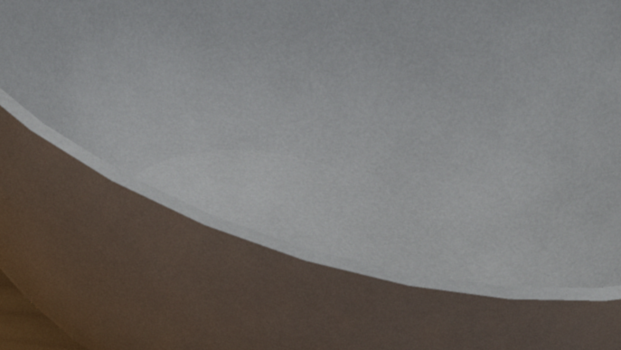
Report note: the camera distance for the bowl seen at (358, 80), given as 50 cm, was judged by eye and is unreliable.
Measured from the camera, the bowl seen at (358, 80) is 58.6 cm away.
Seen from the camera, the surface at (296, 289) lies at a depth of 43.7 cm.
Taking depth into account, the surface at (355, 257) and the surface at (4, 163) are 11.7 cm apart.
